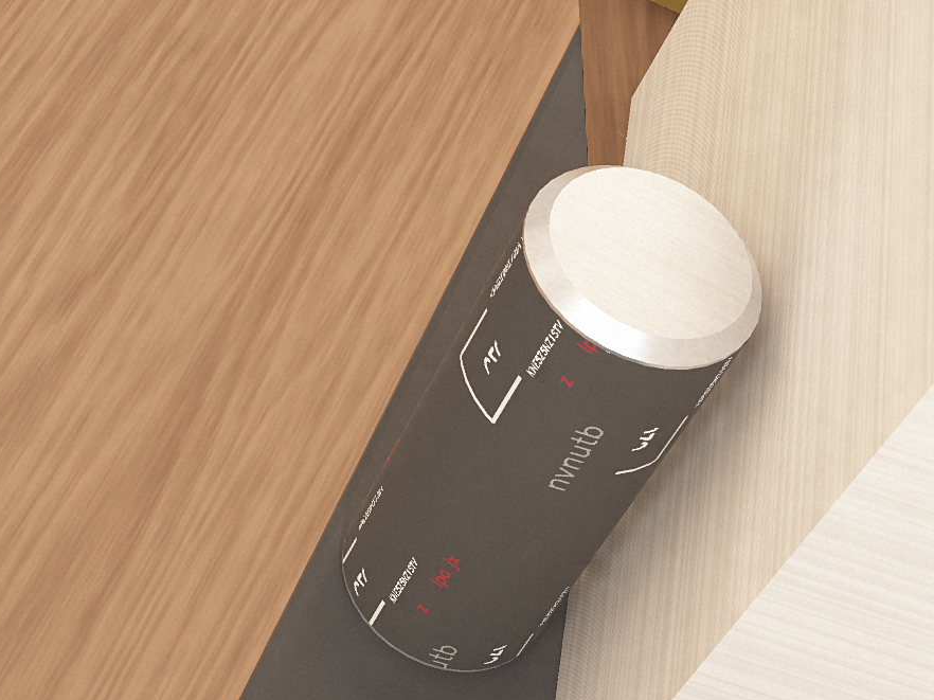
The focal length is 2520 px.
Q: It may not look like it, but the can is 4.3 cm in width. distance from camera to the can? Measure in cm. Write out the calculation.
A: True size ≈ 4.3 cm, as given
Endpoints: (448, 351), (641, 489)
Size in the image = √((641 - 448)² + (489 - 351)²) = 237 px
Distance from the camera = focal length · true size / size in the image = 2520 · 4.3 / 237 = 45.7 cm
